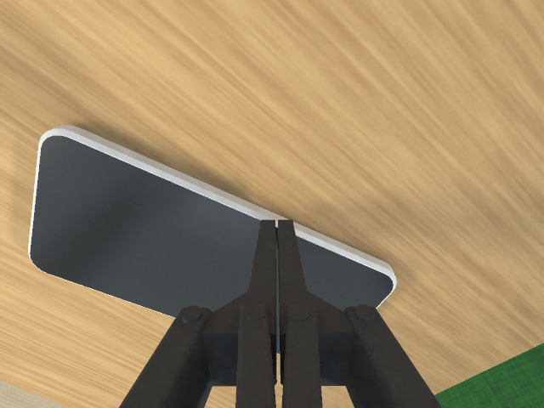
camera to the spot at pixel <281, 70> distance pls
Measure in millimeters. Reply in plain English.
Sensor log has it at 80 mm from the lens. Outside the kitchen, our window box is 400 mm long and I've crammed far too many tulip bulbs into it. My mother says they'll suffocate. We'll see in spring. The distance from the camera to the spot at pixel <281, 70> is 80 mm.
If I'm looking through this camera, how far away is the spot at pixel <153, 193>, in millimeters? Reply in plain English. The depth of the spot at pixel <153, 193> is 92 mm.
